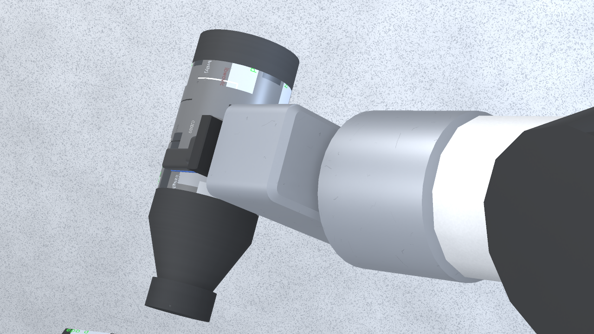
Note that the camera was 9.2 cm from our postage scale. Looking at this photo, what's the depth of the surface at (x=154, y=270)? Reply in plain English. It's 115.3 cm away.
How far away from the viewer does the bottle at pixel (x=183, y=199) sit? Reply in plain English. I'd say 47.3 cm.
